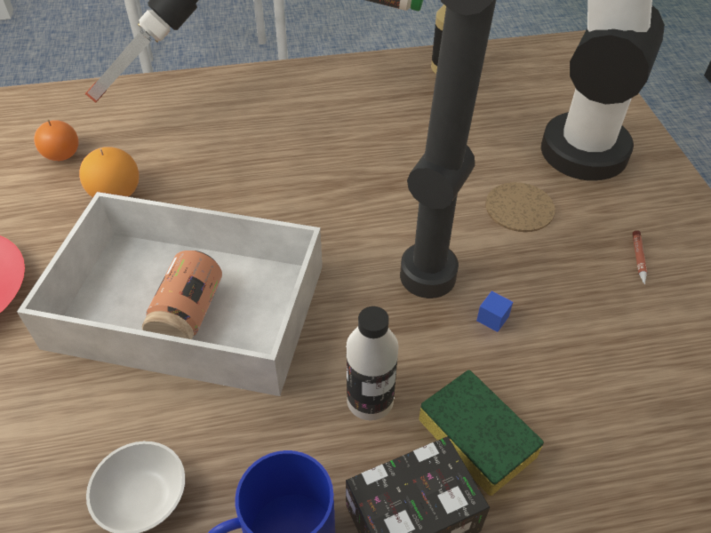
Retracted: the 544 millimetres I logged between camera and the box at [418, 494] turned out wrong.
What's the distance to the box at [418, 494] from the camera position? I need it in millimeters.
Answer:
657 millimetres.
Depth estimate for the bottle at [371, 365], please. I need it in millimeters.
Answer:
694 millimetres.
